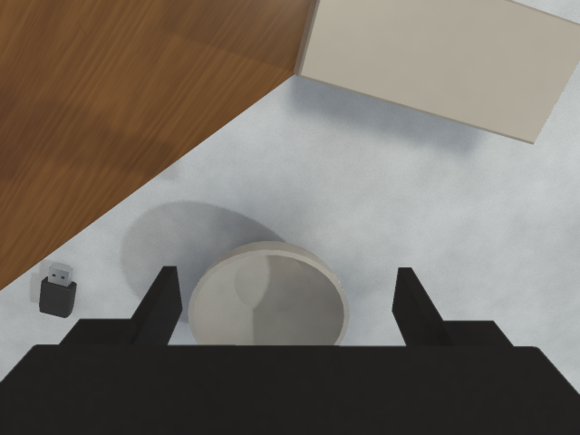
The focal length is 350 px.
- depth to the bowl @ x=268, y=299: 0.23 m
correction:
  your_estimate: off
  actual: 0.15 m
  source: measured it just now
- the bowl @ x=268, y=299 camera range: 0.15 m
